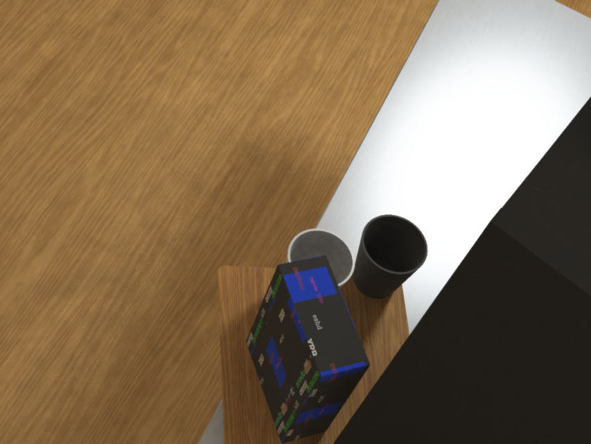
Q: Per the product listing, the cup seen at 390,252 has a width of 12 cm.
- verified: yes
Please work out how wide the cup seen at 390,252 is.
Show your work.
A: Actual size = 12.0 cm (as stated)
So the width is 12.0 cm.
